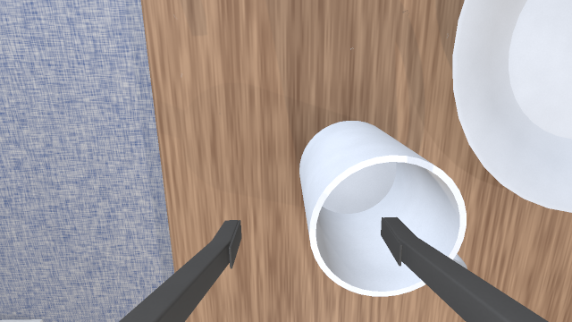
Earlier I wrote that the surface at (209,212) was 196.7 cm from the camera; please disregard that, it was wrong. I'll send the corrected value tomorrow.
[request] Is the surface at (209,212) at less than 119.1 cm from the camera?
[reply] yes
